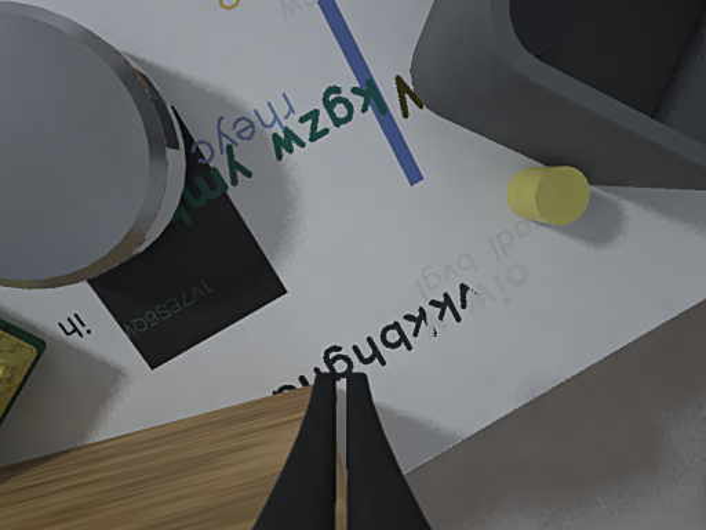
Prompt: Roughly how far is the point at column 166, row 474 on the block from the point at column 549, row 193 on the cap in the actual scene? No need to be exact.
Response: approximately 17 centimetres

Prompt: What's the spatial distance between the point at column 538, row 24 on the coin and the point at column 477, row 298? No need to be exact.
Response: approximately 11 centimetres

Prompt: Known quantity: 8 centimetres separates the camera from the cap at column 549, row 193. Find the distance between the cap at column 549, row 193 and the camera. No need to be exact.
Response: 8 centimetres

